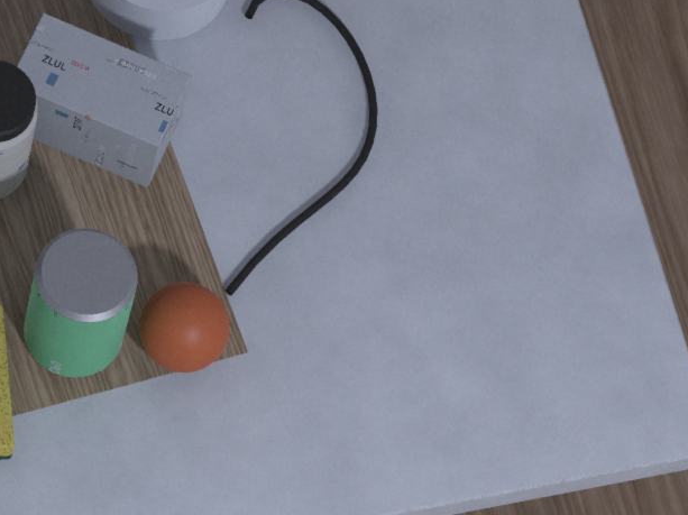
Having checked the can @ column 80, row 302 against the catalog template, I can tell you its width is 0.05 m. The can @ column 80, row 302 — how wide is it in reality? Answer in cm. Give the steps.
Real size ≈ 5.0 cm (given)
Answer: 5.0 cm
